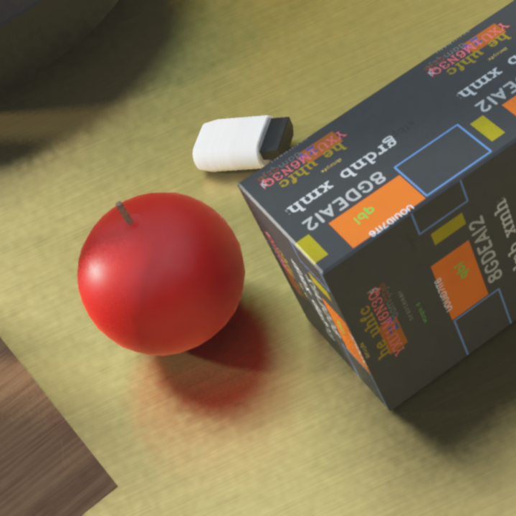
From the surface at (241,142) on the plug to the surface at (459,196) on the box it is 17 cm.
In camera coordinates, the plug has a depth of 58 cm.
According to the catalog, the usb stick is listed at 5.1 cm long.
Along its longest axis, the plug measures 4 cm.
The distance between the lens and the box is 44 cm.
